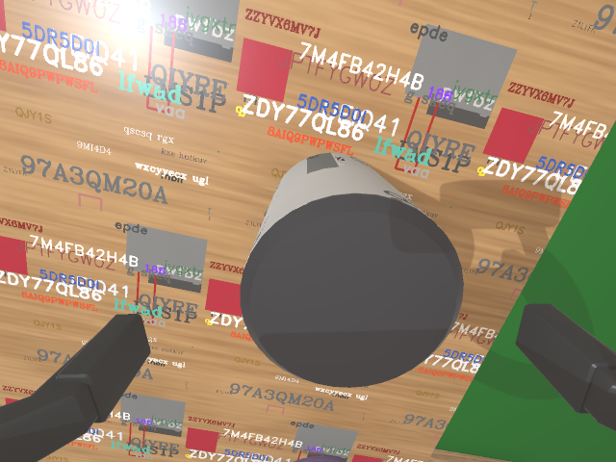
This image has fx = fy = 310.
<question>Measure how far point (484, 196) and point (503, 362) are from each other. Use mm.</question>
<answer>1132 mm</answer>
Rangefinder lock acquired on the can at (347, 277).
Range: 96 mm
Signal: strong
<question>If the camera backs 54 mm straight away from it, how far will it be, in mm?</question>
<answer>150 mm</answer>
